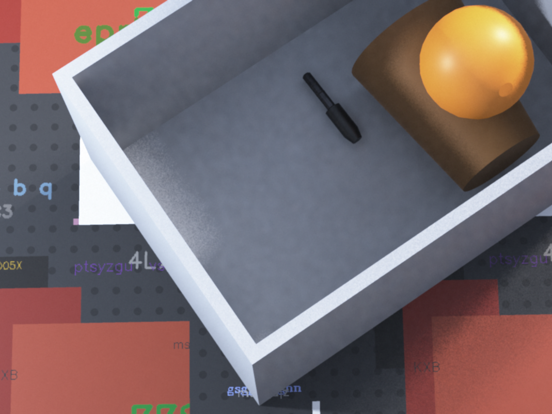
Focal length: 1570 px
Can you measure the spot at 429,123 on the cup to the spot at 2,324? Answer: 305 millimeters.
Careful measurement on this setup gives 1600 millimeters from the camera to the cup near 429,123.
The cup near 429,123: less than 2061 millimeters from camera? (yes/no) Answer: Yes.
